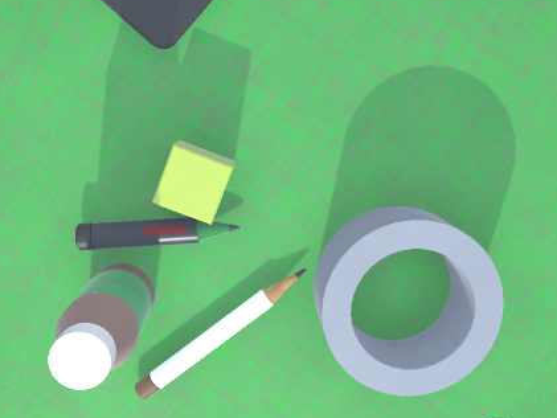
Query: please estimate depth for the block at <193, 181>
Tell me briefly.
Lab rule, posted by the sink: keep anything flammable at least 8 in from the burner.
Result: About 14.5 in from the camera.
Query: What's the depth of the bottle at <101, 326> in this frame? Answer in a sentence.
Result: The camera is 12.7 in from the bottle at <101, 326>.
